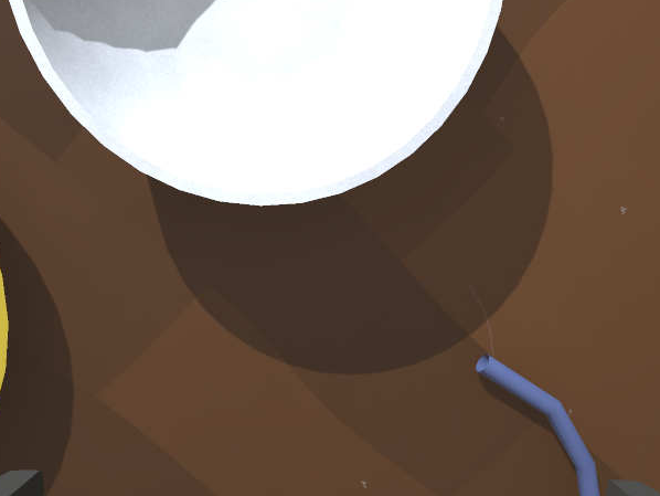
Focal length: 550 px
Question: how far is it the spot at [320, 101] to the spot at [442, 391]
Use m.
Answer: about 0.104 m

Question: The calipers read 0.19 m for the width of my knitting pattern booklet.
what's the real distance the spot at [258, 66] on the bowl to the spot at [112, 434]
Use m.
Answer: about 0.129 m

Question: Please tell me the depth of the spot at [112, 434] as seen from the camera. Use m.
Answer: about 0.185 m

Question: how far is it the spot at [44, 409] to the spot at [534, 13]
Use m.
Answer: about 0.2 m

